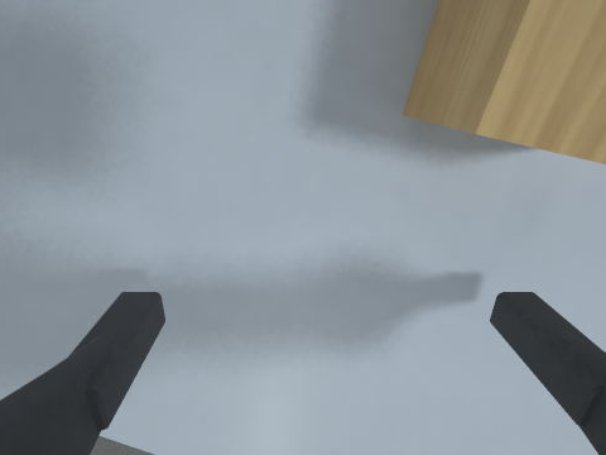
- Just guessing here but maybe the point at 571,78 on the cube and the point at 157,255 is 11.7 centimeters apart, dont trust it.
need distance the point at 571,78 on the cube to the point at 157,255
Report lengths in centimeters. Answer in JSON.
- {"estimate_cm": 9.4}
